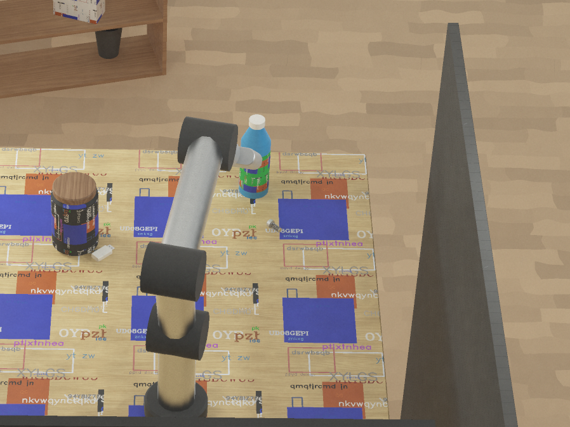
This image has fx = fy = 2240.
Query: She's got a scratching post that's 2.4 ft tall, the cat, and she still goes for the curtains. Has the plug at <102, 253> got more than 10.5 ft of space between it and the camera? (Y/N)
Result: Y
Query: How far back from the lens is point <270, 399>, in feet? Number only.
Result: 12.7
